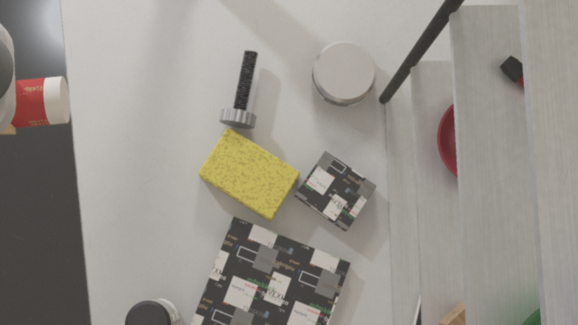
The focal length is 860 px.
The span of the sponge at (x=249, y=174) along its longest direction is 11.3 cm.
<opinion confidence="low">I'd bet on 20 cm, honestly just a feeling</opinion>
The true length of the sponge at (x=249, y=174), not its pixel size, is 11.3 cm.
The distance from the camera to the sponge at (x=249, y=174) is 111.9 cm.
